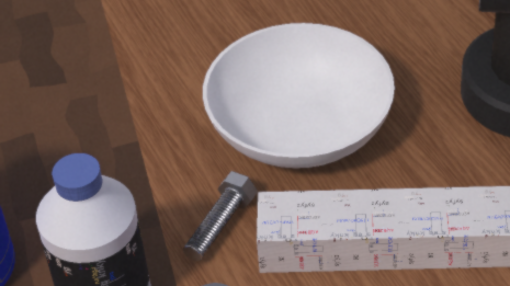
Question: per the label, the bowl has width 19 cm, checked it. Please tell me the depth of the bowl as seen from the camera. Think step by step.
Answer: Real span = 19.0 cm (your figure)
Edge pixels: (203, 95), (393, 95)
Span in the image = 393 - 203 = 190 px
Focal length: about 1330 px
Depth = focal length * real span / span in the image = 1330 * 19.0 / 190 = 133.0 cm
